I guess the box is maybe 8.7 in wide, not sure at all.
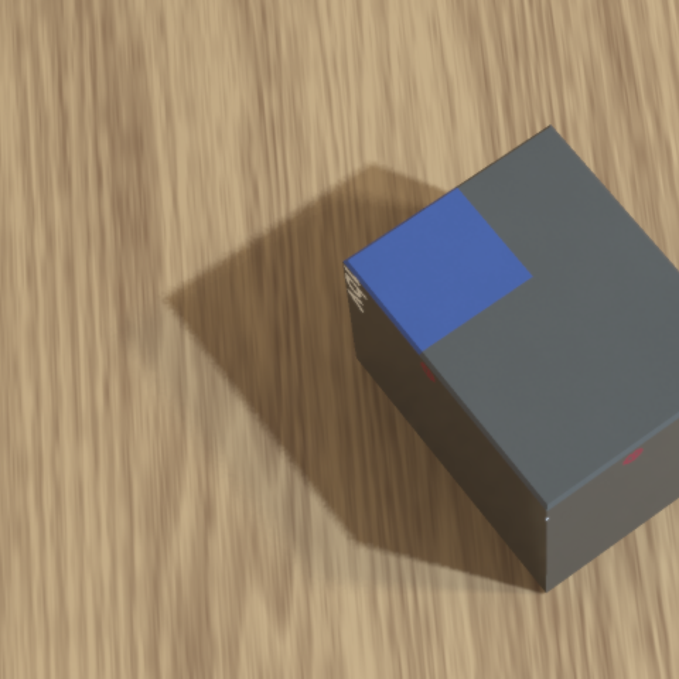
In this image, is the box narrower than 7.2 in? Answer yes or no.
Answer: Yes.
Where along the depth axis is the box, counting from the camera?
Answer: About 21.7 in from the camera.
